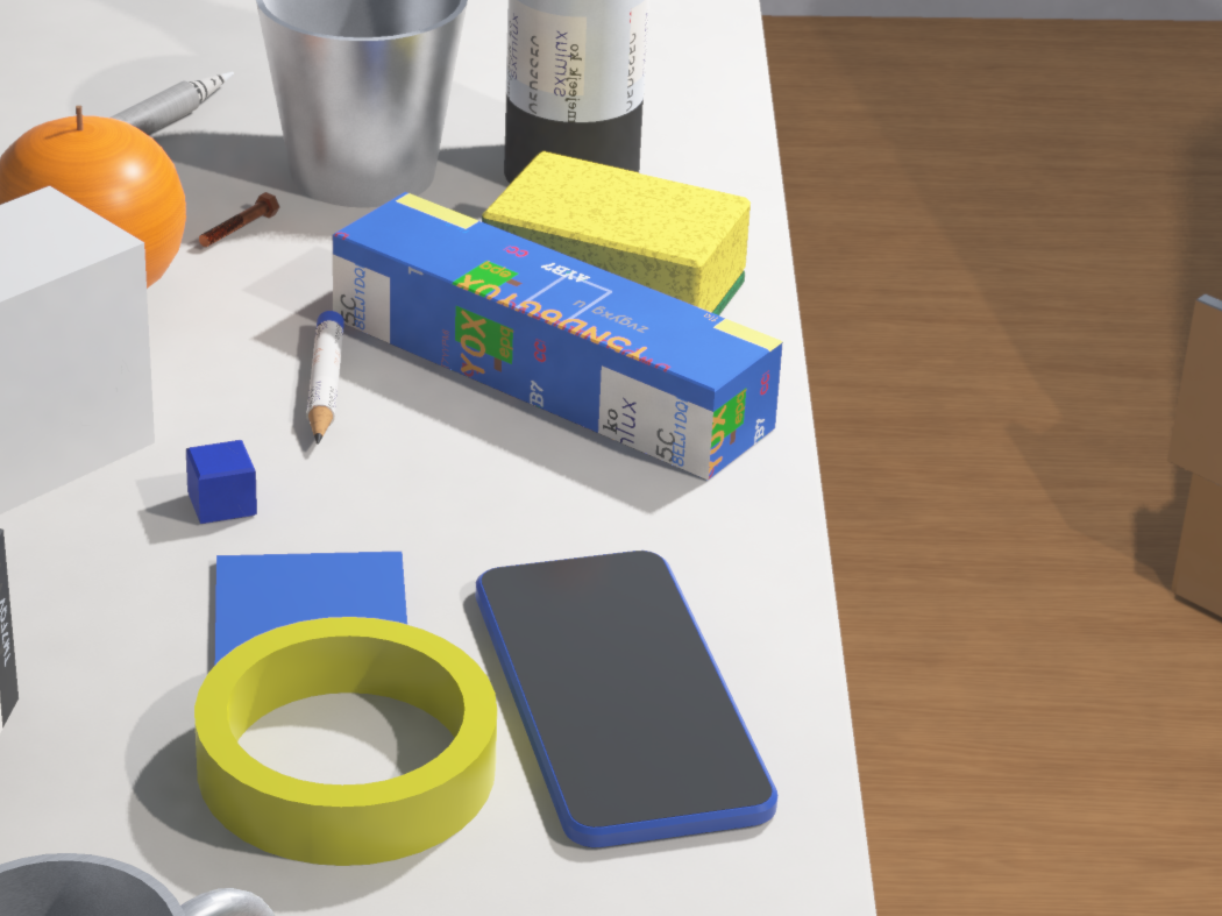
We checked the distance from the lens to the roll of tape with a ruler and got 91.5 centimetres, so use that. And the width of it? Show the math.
Depth ~ 91.5 cm (as stated)
Edges: (196, 741), (496, 741)
Size in pixels = 496 - 196 = 300 px
Focal length ~ 2900 px
True size = depth * size in pixels / focal length = 91.5 * 300 / 2900 = 9.5 cm
